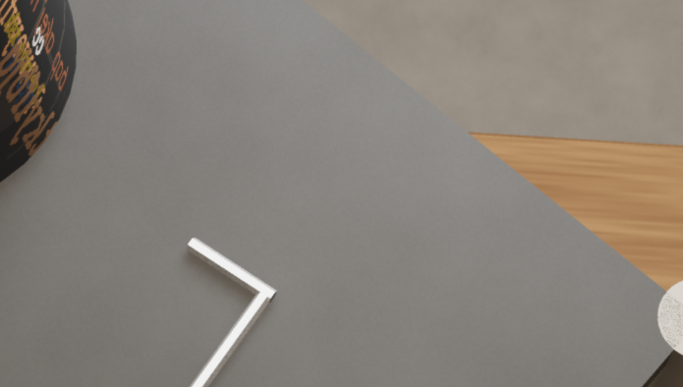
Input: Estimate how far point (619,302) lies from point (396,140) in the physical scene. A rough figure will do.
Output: around 0.07 m
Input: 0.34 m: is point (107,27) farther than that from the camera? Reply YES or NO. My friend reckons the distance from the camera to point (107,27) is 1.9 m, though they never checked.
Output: YES
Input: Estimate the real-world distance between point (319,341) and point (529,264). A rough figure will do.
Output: around 0.05 m
